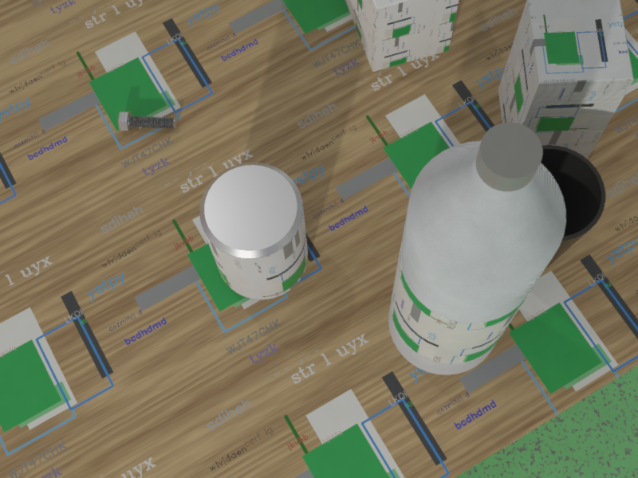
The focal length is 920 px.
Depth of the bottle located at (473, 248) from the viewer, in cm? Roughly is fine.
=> 49 centimetres or so.
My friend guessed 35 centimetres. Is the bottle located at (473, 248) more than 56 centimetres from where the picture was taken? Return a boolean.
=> False
